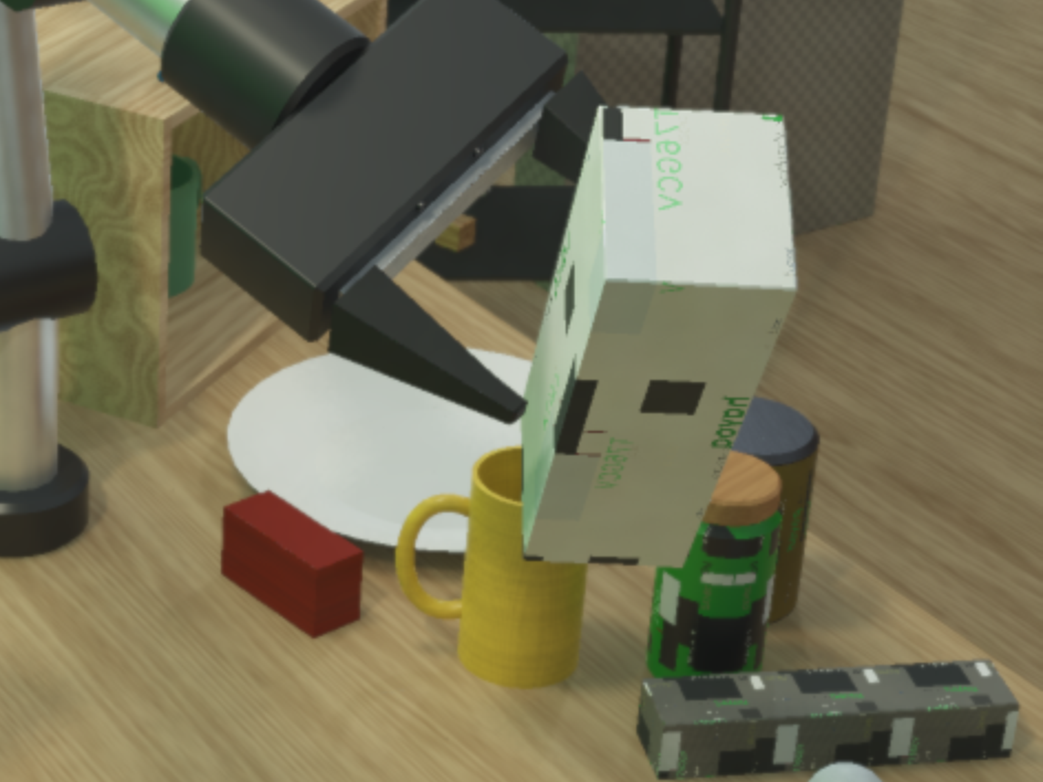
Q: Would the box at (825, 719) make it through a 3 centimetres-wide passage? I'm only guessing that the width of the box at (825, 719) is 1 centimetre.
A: nope
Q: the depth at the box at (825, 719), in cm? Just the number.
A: 139
